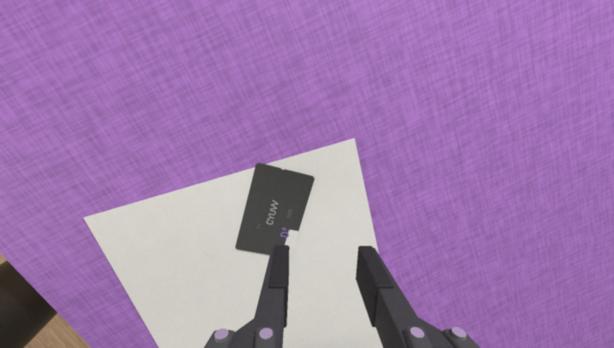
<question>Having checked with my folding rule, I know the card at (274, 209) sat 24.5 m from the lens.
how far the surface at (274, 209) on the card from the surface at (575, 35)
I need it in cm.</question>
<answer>31.6 cm</answer>
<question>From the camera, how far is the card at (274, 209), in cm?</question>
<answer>I think there's been a mix-up: it looks like 24.5 cm, not 24.5 m.</answer>
